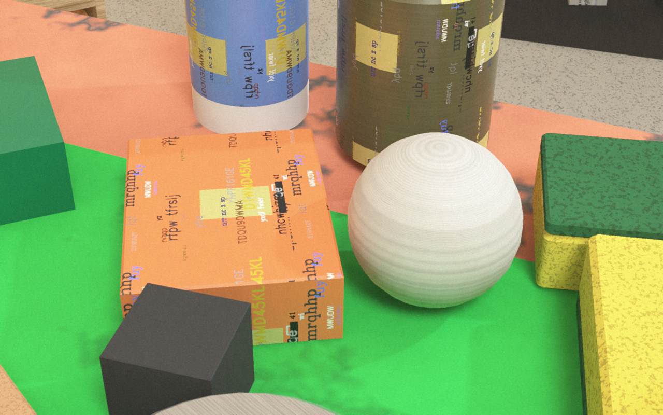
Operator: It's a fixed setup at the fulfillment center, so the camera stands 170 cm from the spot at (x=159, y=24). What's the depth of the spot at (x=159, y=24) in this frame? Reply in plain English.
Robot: 170 cm.
